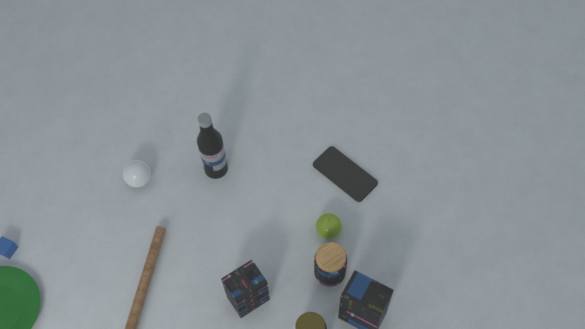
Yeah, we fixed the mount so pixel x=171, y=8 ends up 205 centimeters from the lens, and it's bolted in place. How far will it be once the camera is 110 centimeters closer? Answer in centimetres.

95 centimeters.

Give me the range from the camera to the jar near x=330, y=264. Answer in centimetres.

155 centimeters.

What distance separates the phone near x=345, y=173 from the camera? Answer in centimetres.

176 centimeters.

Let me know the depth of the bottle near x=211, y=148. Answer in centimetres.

165 centimeters.

